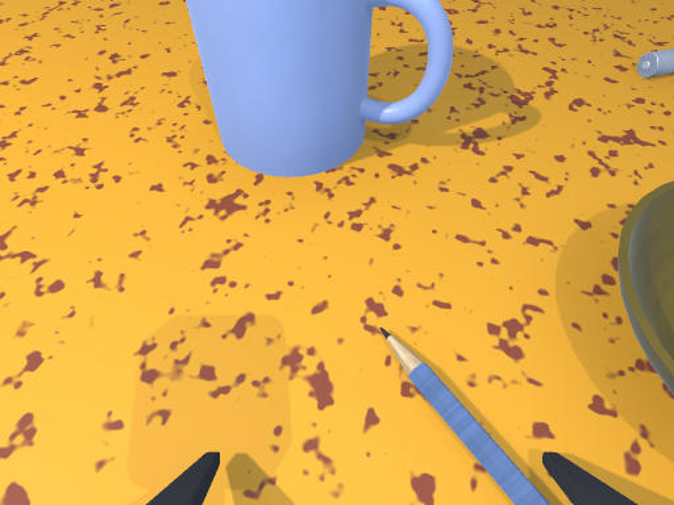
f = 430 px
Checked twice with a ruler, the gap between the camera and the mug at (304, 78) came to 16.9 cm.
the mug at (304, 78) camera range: 16.9 cm
